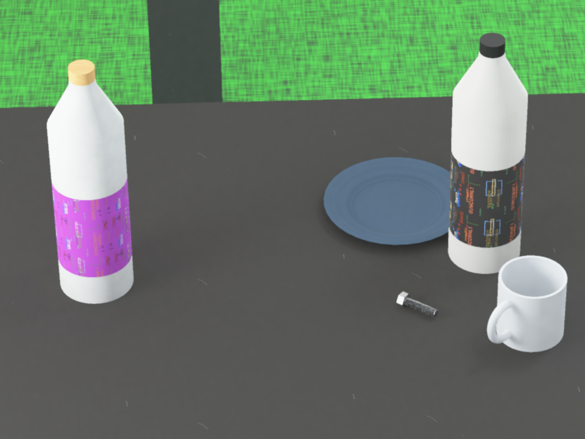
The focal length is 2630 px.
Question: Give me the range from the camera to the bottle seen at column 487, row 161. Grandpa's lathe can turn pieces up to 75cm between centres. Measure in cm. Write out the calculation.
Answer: True span ≈ 8.7 cm
Opposite edges: (451, 151), (524, 154)
Apparent span = √((524 - 451)² + (154 - 151)²) = 73 px
Depth = focal length · true span / apparent span = 2630 · 8.7 / 73 = 313.4 cm
